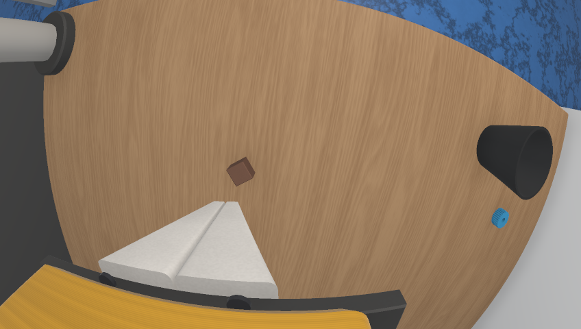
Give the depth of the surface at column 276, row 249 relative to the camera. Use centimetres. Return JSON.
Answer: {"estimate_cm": 27.1}
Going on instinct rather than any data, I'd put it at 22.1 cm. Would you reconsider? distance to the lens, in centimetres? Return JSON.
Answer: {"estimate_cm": 27.1}
